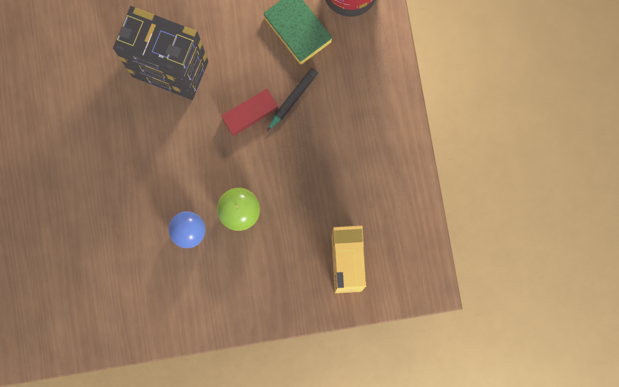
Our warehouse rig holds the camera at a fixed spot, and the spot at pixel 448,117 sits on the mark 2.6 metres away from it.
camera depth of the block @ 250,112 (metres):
1.8
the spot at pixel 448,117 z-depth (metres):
2.6
